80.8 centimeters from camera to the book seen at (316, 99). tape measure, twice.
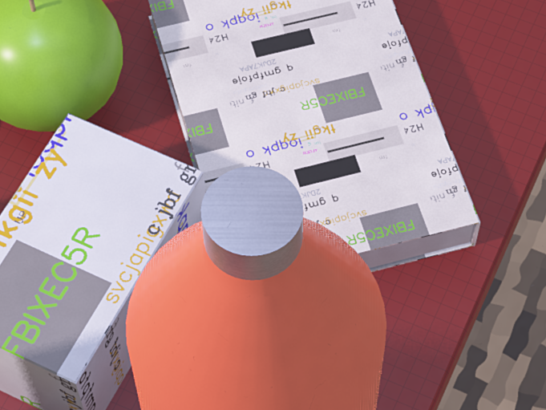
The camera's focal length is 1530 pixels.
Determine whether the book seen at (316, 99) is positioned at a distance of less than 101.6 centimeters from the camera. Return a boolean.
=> true
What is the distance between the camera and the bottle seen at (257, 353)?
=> approximately 47.5 centimeters
